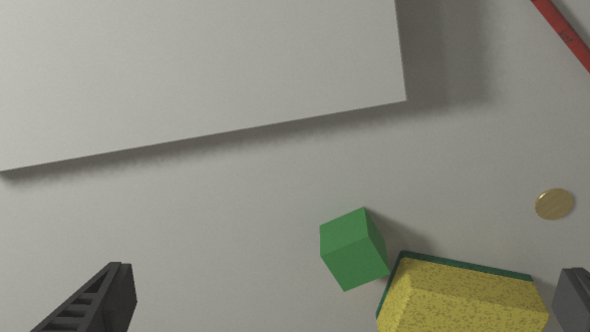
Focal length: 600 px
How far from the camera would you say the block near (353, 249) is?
0.33 m.
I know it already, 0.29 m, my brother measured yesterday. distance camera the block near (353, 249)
That's 0.29 m.
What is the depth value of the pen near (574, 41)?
The camera is 0.26 m from the pen near (574, 41).
